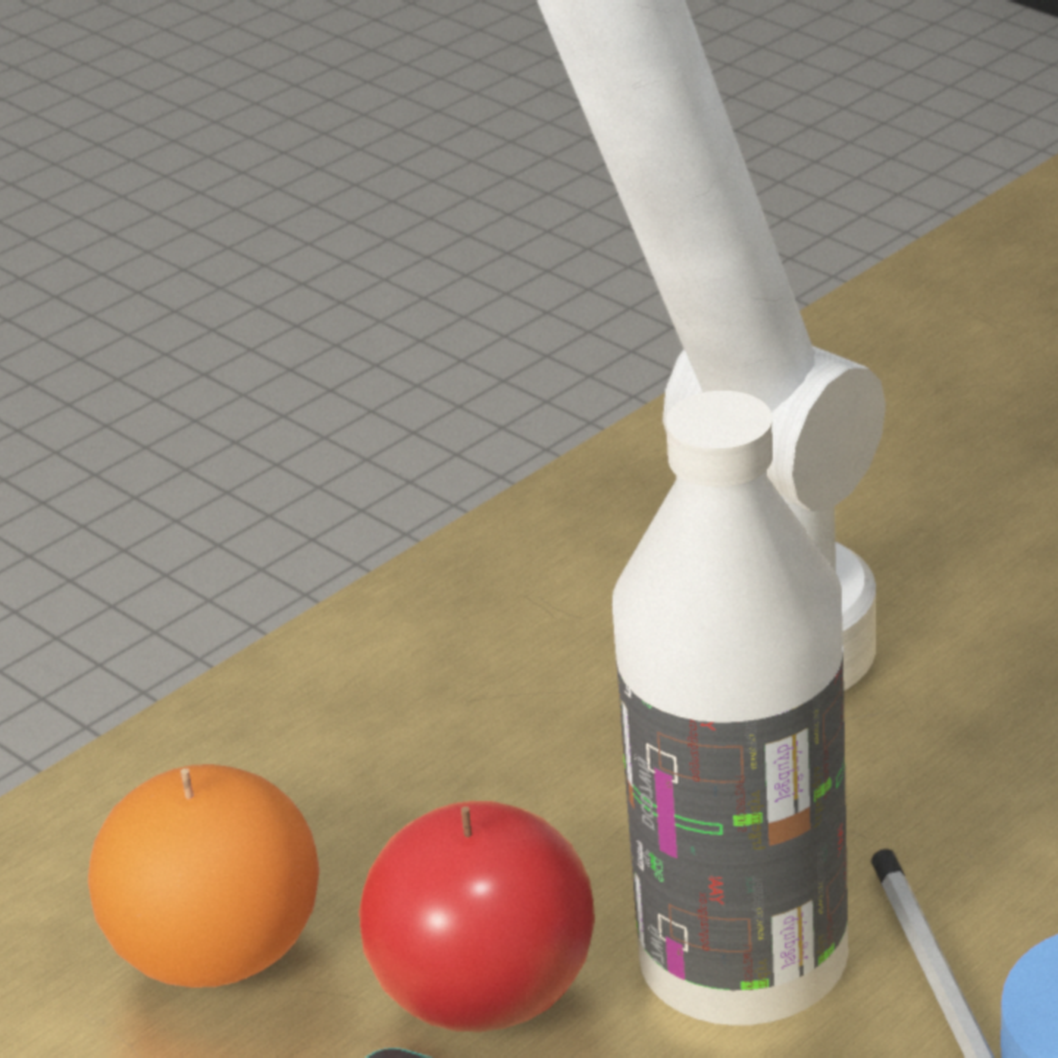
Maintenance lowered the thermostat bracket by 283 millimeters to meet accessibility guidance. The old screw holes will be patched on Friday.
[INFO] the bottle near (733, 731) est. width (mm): 66
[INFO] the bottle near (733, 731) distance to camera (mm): 835
